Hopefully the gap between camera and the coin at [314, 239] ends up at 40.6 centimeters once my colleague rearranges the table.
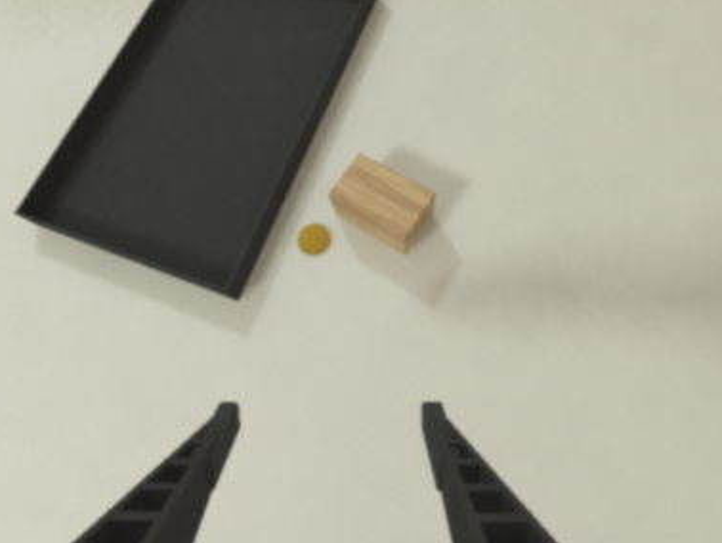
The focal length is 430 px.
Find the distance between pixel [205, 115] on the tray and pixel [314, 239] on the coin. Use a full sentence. The segment joining pixel [205, 115] on the tray and pixel [314, 239] on the coin has a length of 14 centimeters.
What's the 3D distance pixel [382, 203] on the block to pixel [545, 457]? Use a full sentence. The 3D distance between pixel [382, 203] on the block and pixel [545, 457] comes to 16.4 centimeters.
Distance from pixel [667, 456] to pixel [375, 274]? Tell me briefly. The distance from pixel [375, 274] to pixel [667, 456] is 18 centimeters.
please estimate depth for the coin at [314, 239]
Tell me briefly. The depth of the coin at [314, 239] is 28.4 centimeters.
